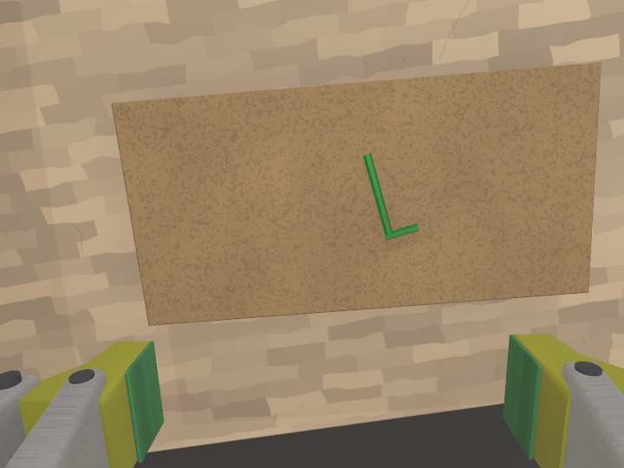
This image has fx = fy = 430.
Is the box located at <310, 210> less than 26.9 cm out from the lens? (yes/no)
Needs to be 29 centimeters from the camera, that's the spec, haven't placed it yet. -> Yes.
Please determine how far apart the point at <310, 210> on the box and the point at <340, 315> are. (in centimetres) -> 8.2
